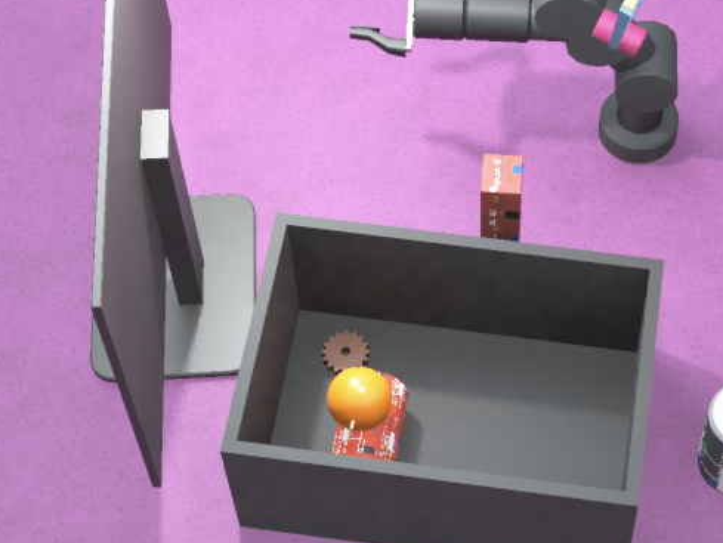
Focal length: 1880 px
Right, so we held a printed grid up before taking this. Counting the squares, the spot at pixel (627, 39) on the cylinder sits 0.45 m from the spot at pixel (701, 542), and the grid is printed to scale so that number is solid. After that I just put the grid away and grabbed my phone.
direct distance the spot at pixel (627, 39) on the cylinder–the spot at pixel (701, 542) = 0.45 m.
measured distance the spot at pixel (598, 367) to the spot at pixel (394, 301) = 0.2 m.
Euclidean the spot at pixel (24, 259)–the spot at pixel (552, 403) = 0.53 m.
